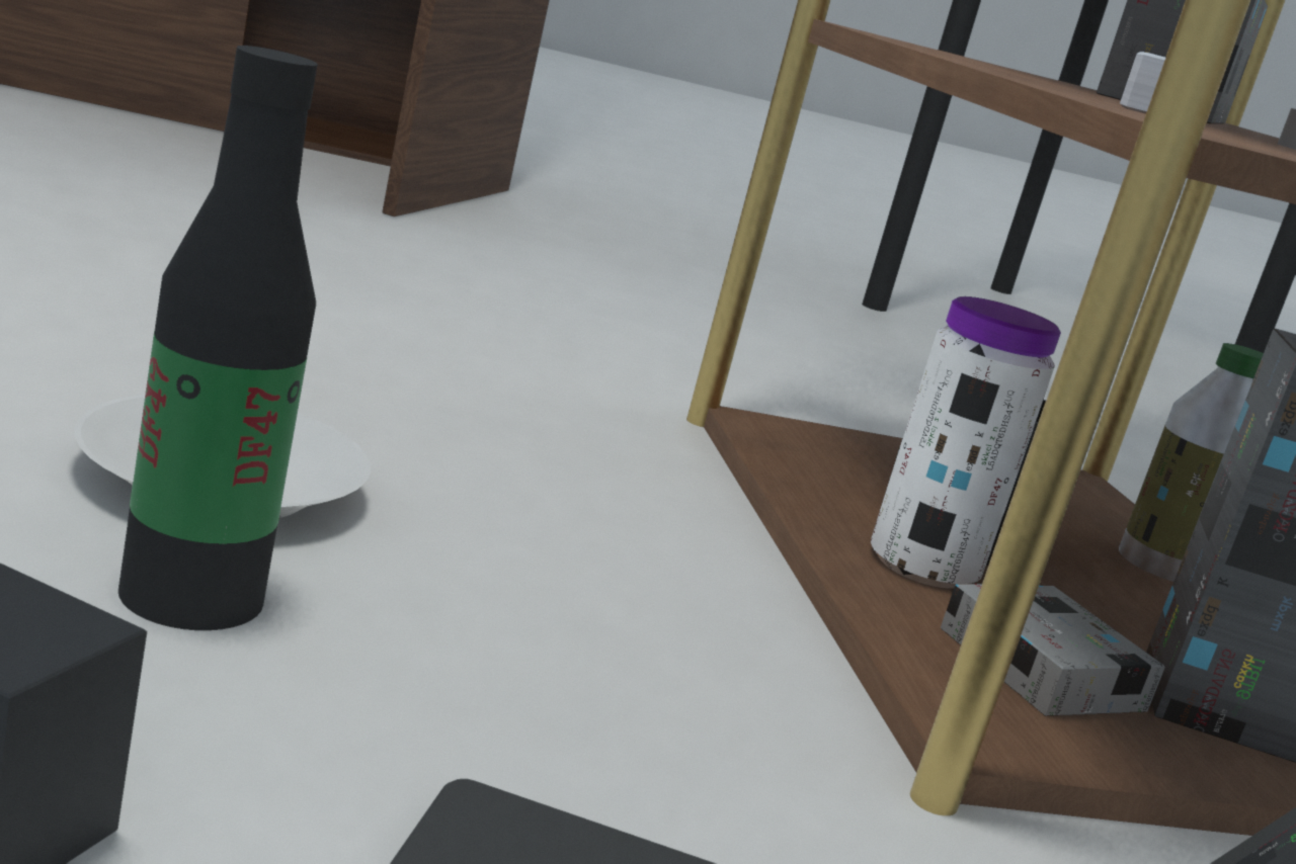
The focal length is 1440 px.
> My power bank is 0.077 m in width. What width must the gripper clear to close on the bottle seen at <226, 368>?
0.058 m
